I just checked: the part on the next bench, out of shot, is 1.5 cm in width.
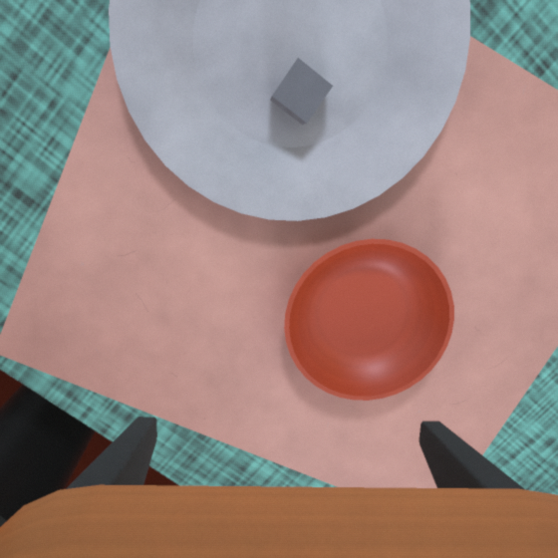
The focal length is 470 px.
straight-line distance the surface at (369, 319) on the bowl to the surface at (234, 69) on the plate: 17.4 cm
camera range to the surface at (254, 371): 32.2 cm
